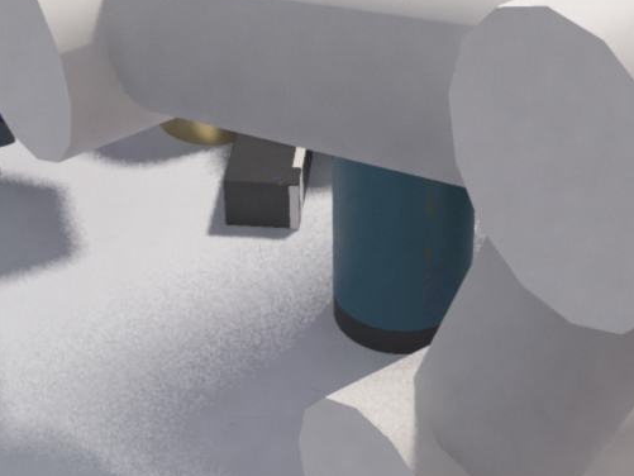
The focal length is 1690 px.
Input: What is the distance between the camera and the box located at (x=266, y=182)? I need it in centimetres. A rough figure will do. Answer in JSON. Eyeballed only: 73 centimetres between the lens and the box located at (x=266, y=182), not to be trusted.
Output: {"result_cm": 88}
